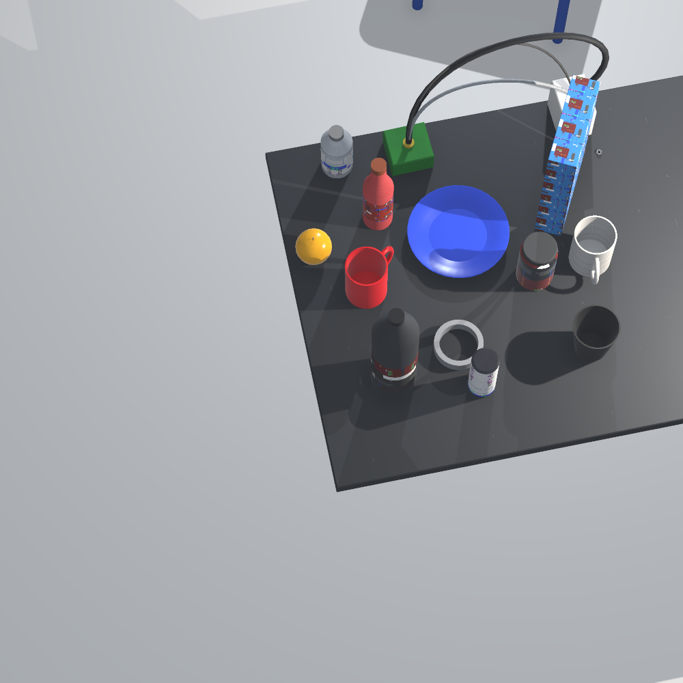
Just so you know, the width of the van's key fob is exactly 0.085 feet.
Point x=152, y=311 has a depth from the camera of 16.1 feet.
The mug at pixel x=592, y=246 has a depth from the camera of 12.9 feet.
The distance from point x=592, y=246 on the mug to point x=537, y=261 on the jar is 0.7 feet.
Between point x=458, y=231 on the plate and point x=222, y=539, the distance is 3.7 feet.
